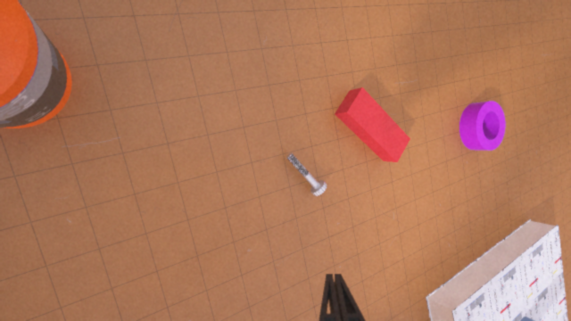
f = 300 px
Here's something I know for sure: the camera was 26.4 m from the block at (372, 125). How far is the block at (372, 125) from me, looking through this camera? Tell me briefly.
26.4 m can't be right. It looks like about 26.4cm.
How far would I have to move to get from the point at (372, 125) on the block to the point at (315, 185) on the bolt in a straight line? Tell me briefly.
Approximately 7.3cm.
